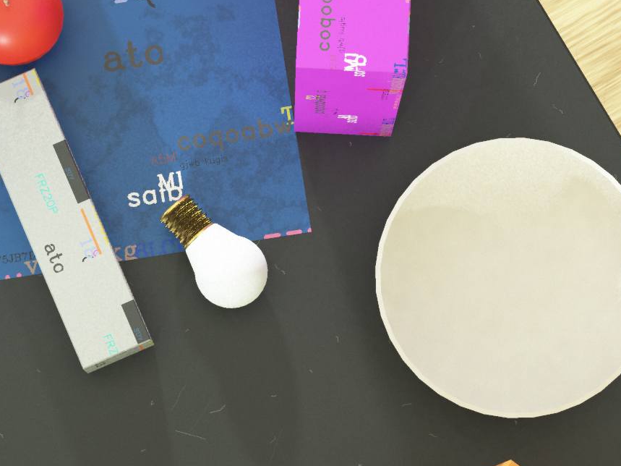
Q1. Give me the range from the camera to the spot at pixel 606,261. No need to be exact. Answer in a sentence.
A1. Seen from the camera, the spot at pixel 606,261 lies at a depth of 1.5m.

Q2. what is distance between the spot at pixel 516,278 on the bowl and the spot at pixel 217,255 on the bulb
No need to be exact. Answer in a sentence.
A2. The spot at pixel 516,278 on the bowl and the spot at pixel 217,255 on the bulb are 0.2m apart.

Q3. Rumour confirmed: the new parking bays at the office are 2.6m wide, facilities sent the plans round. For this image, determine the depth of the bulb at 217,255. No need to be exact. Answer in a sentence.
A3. The camera sees the bulb at 217,255 at a depth of 1.5m.

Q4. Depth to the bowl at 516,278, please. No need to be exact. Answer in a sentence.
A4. The z-distance from the camera to the bowl at 516,278 is 1.5m.

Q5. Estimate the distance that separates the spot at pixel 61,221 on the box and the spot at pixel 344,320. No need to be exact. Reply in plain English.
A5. Straight-line distance, the spot at pixel 61,221 on the box to the spot at pixel 344,320: 0.2m.

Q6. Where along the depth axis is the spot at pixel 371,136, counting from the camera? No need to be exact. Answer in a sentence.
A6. In camera coordinates, the spot at pixel 371,136 has a depth of 1.5m.

